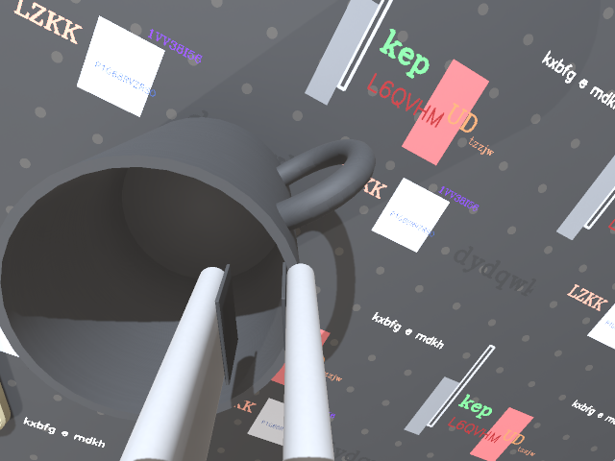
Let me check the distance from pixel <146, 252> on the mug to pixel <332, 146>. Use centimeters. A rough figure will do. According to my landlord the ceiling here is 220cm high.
About 11cm.
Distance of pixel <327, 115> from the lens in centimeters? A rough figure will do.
About 20cm.
